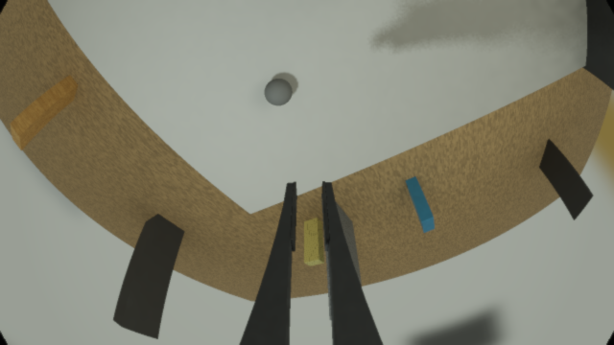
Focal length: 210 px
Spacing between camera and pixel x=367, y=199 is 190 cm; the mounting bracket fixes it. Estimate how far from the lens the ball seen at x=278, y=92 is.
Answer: ~26 cm
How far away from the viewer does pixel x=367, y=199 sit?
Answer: 190 cm
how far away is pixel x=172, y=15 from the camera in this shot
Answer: ~20 cm
